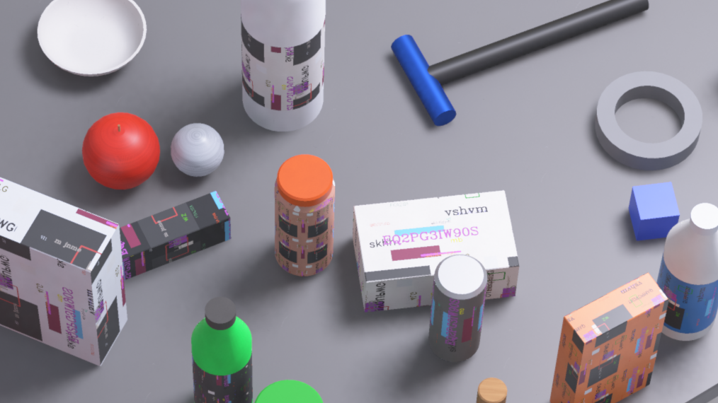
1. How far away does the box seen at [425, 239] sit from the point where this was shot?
2.91 meters
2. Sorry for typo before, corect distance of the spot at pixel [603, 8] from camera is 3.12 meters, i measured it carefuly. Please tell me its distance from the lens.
3.12 meters
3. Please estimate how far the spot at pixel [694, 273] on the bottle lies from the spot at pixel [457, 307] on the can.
0.24 meters
